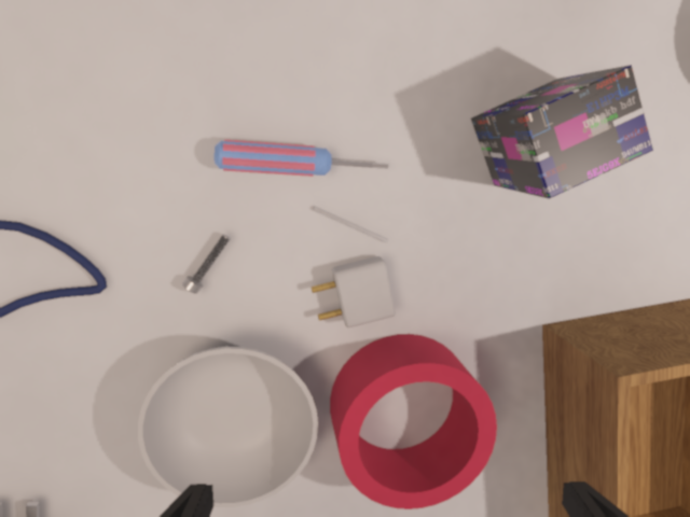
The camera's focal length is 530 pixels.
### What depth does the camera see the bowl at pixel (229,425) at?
approximately 35.3cm

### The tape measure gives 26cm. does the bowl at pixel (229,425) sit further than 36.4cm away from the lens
no

